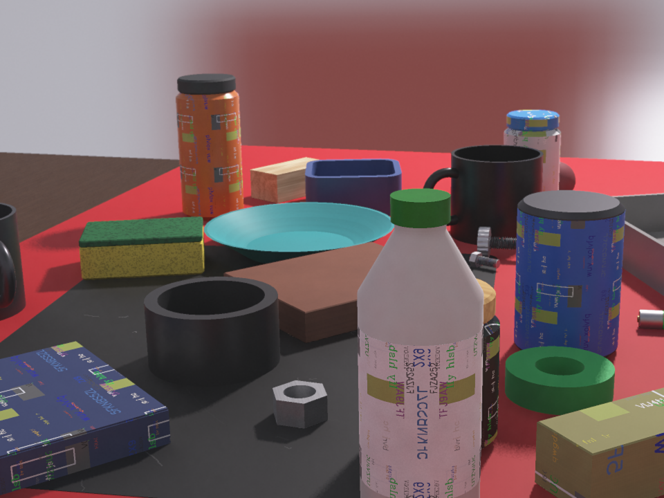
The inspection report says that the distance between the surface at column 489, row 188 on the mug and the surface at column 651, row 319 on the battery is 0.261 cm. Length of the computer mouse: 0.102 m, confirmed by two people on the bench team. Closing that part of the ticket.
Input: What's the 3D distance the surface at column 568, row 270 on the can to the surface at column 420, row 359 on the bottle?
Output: ~0.242 m
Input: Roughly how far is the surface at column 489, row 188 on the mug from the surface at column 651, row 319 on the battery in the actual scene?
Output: About 0.261 m, going by the photo. Is 0.261 cm a typo?
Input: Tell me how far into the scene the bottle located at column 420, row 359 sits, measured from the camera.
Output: ~0.525 m
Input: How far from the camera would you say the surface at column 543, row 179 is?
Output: ~1.15 m
